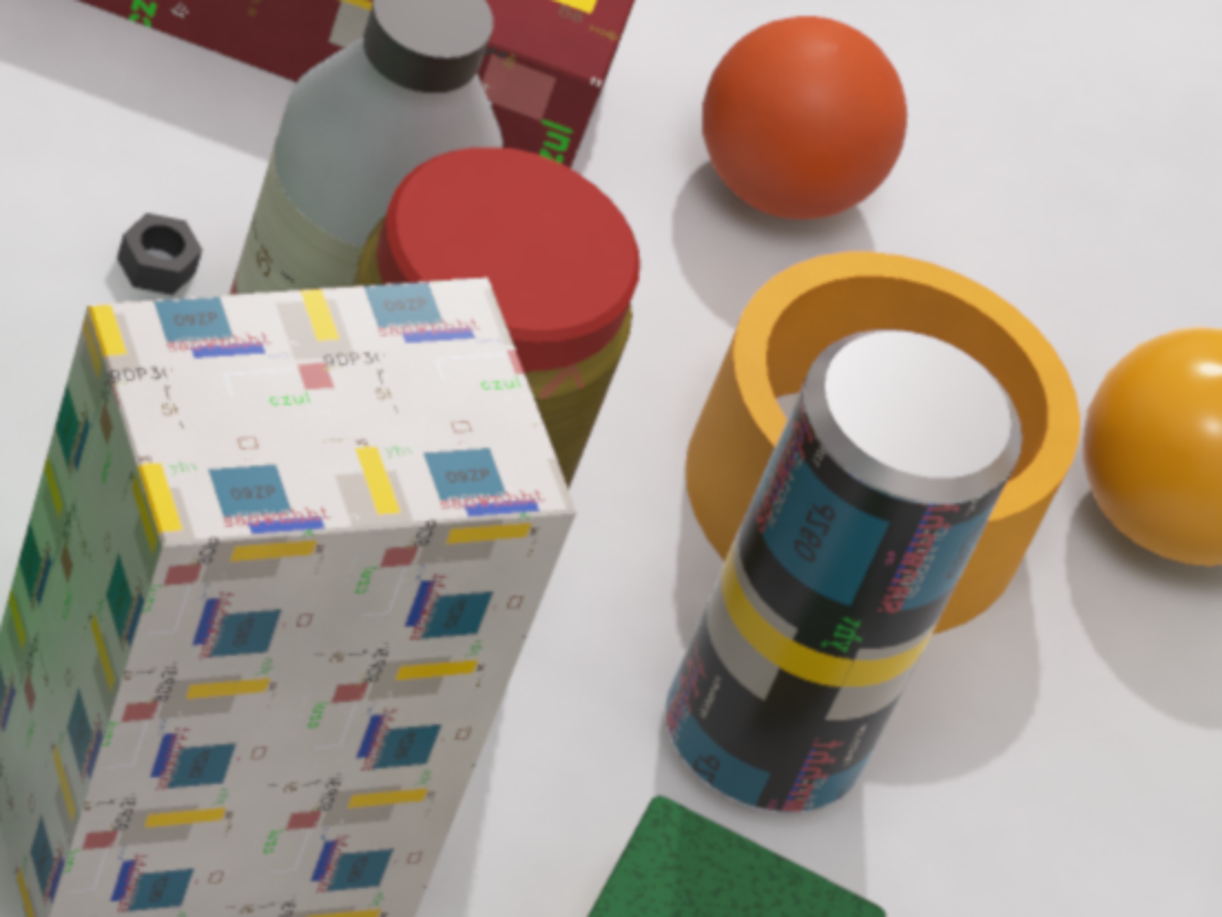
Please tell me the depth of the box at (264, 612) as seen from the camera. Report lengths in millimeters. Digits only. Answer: 1126
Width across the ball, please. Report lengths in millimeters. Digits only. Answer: 55
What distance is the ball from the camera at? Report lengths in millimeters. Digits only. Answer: 1381
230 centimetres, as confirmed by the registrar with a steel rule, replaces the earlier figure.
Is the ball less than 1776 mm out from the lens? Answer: no
